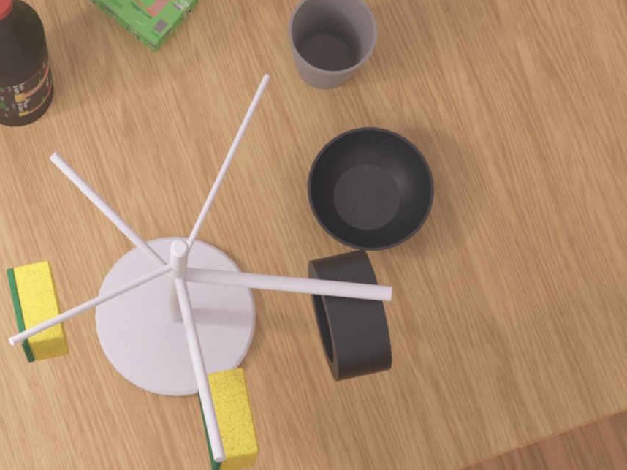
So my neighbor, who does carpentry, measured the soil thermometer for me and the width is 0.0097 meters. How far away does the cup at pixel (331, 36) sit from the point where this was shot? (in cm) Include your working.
Real size: about 9.0 cm
Edge pixels: (296, 68), (363, 1)
Size in pixels = sqrt((363 - 296)^2 + (68 - 1)^2) = 95 px
Focal length: about 2180 px
Depth = focal length * real size / size in pixels = 2180 * 9.0 / 95 = 206.5 cm
